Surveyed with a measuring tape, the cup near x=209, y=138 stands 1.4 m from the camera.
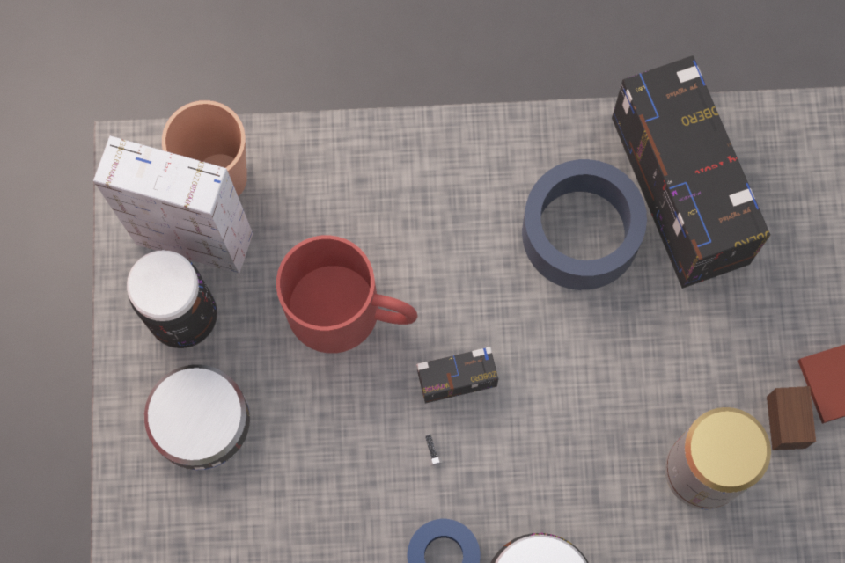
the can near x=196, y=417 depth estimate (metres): 1.34
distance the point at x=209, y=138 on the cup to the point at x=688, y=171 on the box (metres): 0.41
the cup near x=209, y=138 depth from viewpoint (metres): 1.4
